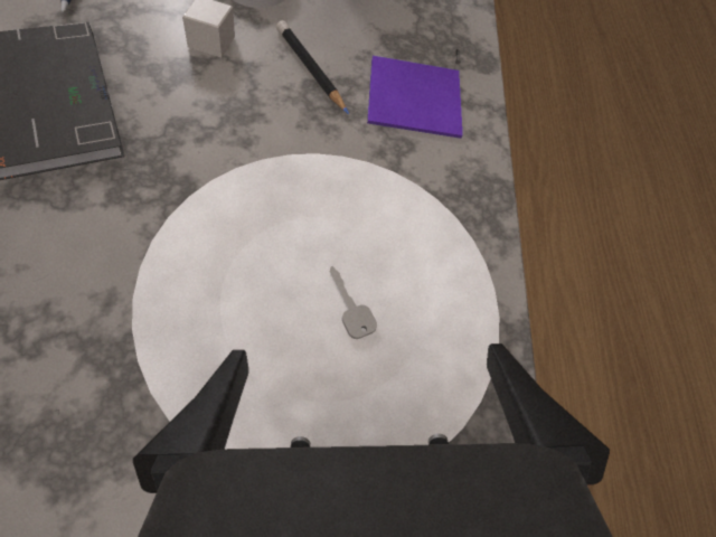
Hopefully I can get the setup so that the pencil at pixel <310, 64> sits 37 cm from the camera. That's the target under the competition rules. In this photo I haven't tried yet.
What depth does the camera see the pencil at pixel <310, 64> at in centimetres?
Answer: Around 42 cm.
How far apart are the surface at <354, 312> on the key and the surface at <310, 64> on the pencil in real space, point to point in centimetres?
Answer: About 23 cm, straight-line.
